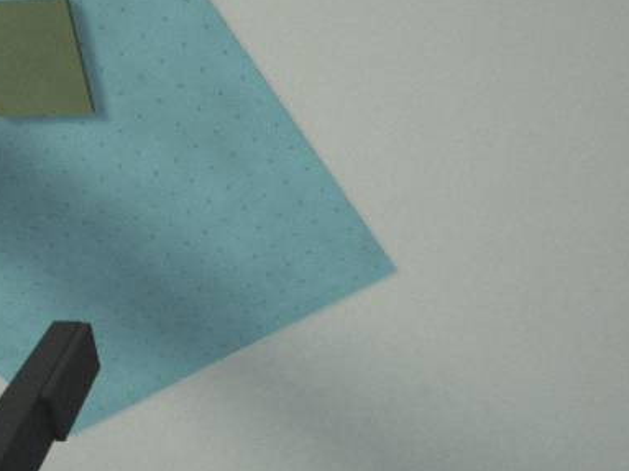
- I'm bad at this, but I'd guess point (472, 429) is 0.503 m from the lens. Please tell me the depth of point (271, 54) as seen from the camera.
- 0.286 m
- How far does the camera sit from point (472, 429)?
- 0.391 m
